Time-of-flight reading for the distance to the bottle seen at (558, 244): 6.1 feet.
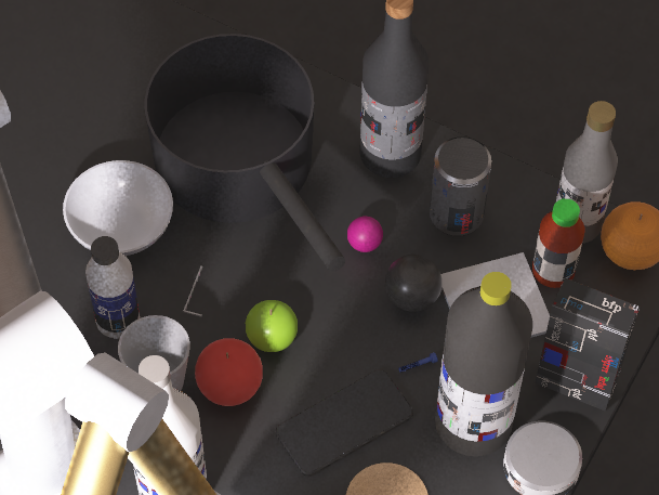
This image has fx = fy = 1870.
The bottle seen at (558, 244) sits 6.1 feet from the camera.
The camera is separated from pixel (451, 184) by 6.2 feet.
